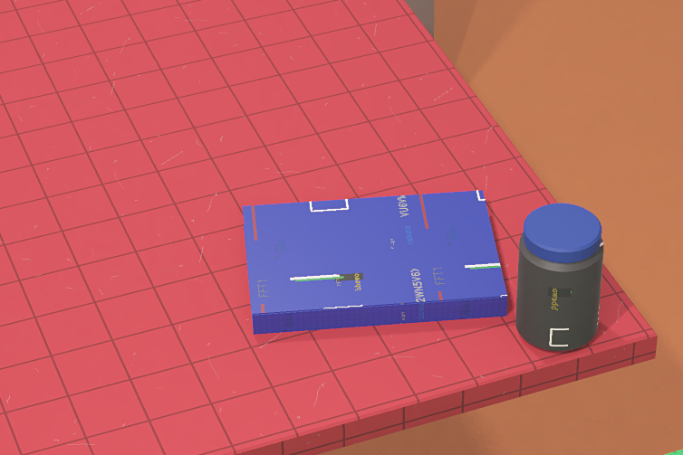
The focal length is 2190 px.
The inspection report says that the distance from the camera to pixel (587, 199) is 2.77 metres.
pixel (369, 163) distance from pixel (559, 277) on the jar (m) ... 0.25
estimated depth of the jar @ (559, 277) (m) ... 1.4
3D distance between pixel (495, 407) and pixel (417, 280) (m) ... 1.02
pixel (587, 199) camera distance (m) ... 2.77
